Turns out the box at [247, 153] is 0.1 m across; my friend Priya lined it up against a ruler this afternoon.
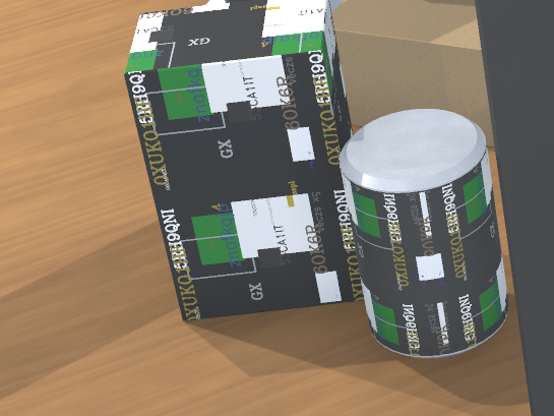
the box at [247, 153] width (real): 0.1 m
